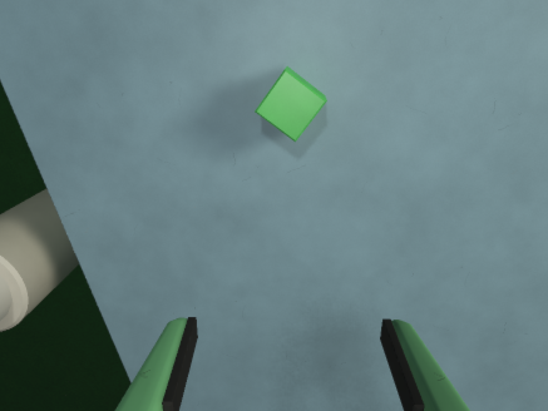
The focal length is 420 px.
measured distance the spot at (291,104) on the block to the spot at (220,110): 6.4 centimeters.
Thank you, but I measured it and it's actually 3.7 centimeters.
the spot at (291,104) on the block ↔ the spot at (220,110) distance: 3.7 centimeters.
